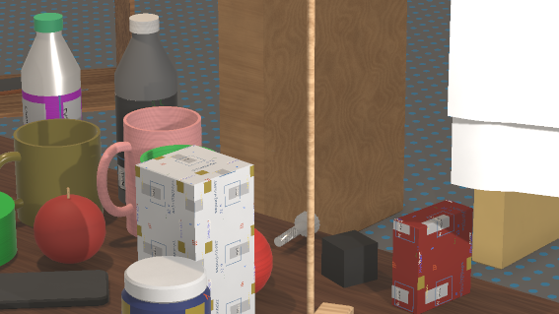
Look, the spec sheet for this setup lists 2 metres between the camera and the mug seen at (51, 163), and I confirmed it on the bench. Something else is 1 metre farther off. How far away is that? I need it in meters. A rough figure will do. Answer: 3 metres.
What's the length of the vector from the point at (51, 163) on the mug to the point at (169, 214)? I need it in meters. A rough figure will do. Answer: 0.3 metres.
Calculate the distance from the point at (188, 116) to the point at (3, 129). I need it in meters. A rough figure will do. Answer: 2.4 metres.
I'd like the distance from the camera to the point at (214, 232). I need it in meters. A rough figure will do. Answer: 1.7 metres.
